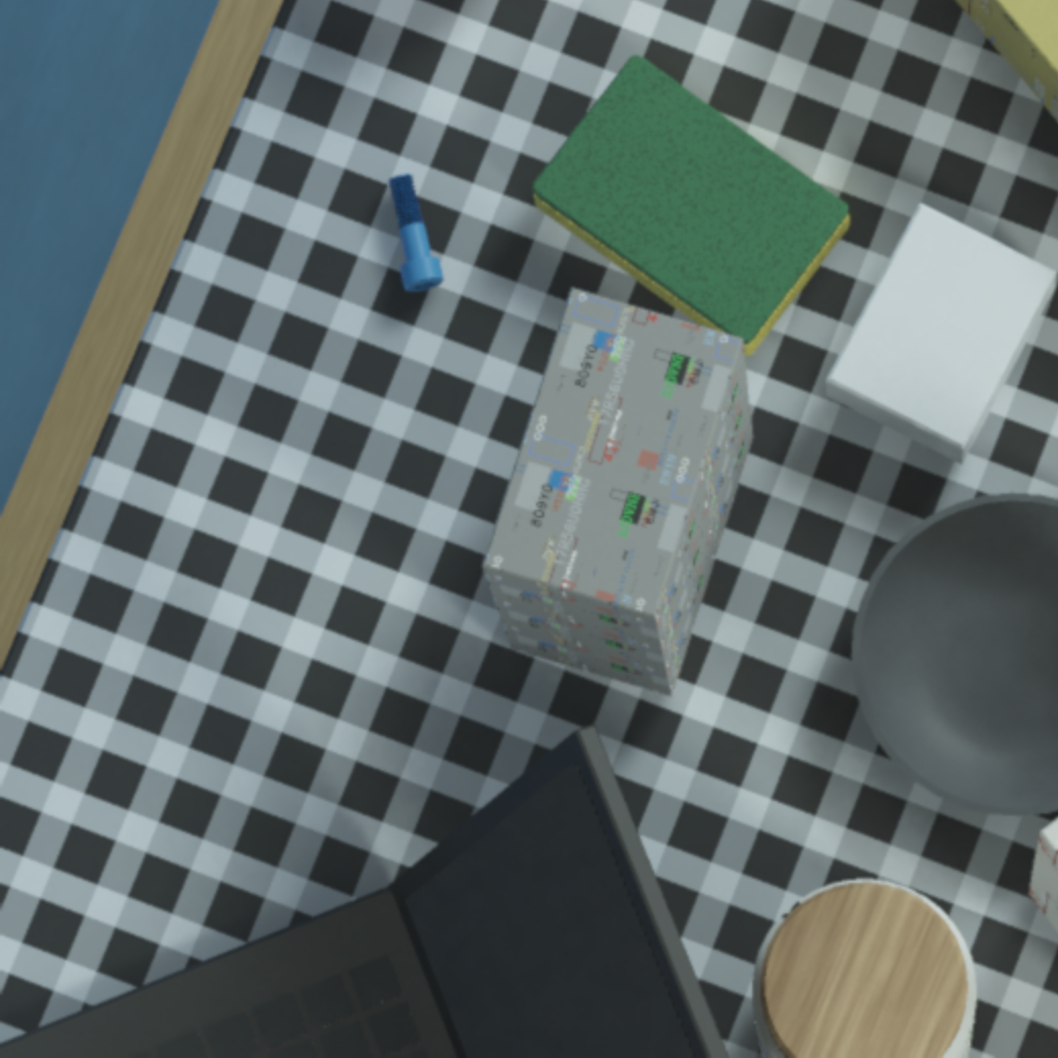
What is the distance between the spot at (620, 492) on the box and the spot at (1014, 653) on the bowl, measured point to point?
22 centimetres
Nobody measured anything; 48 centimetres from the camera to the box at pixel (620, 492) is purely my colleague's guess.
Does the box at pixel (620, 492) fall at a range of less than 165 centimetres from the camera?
no
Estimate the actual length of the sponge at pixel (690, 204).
11 centimetres
